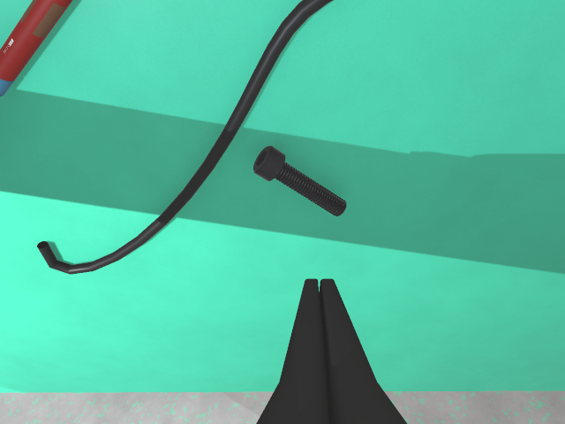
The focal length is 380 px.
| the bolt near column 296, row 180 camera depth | 0.187 metres |
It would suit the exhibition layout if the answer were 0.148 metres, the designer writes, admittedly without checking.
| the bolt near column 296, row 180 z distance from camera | 0.187 metres |
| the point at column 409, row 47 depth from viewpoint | 0.154 metres |
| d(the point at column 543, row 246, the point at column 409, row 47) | 0.163 metres |
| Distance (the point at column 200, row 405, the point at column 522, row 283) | 0.433 metres |
